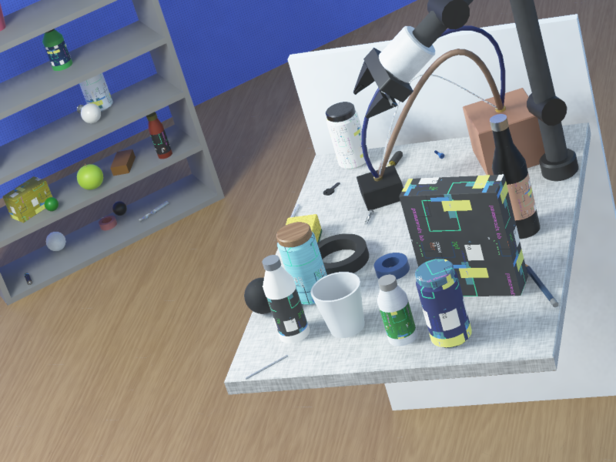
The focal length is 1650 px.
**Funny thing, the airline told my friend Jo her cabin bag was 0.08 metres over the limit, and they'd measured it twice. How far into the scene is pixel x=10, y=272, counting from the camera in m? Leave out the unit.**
4.75

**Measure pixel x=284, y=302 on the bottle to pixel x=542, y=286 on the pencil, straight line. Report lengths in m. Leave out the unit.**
0.43

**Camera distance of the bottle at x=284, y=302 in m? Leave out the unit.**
2.79

